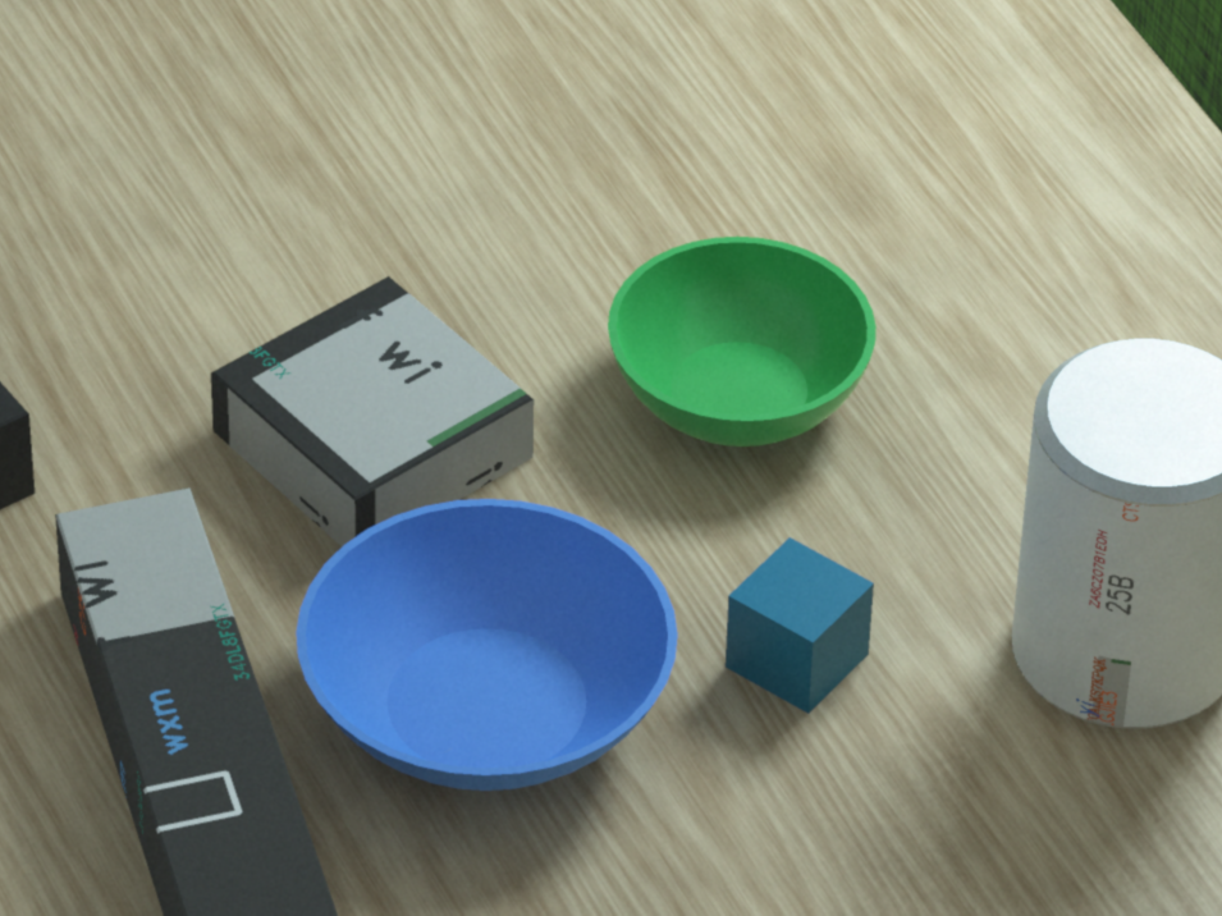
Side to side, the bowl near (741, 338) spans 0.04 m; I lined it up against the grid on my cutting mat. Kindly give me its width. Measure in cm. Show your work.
Real size ≈ 4.0 cm (given)
So the width is 4.0 cm.
